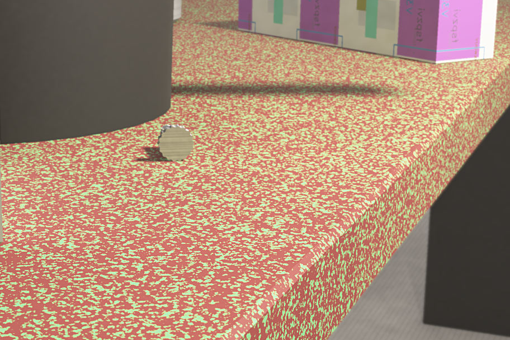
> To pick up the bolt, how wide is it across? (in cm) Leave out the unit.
1.2
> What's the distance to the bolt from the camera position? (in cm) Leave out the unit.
36.1
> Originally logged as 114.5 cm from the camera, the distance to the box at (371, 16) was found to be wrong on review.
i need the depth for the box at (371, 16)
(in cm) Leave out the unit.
62.9
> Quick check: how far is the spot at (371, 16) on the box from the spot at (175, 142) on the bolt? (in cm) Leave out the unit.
30
